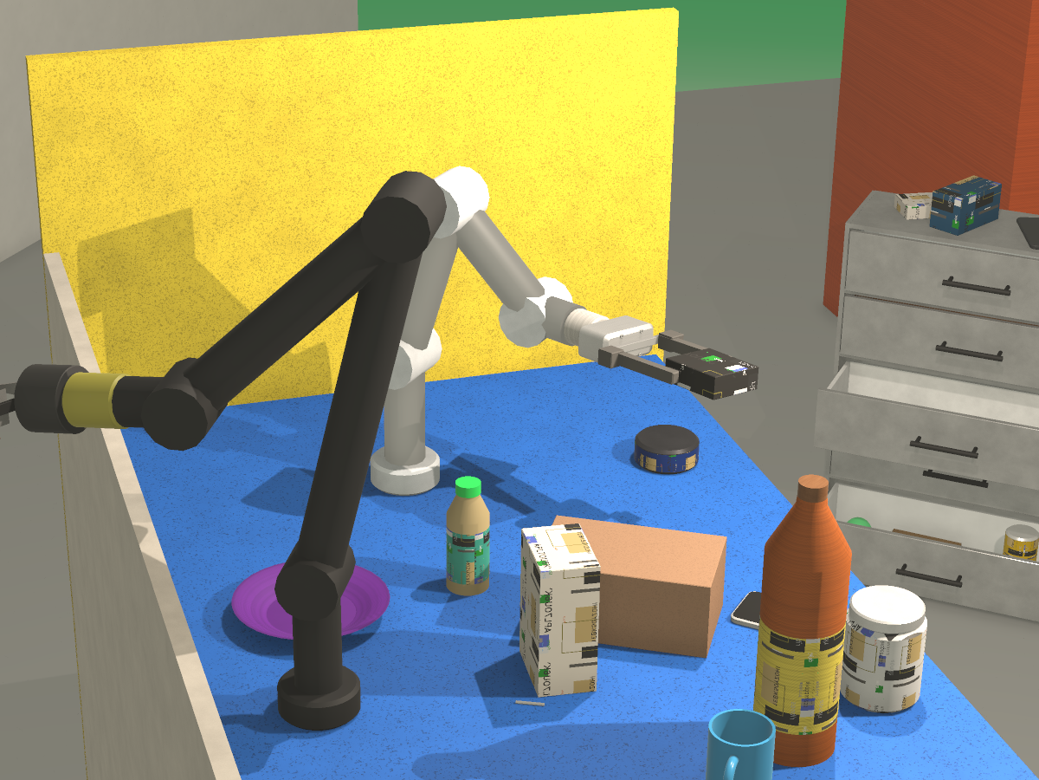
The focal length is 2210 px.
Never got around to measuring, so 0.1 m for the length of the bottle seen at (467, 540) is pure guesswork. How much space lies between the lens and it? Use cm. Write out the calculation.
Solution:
Actual size: about 14.4 cm
Opposite edges: (467, 477), (467, 594)
Apparent size = 594 - 477 = 117 px
Depth = focal length * actual size / apparent size = 2210 * 14.4 / 117 = 272.0 cm
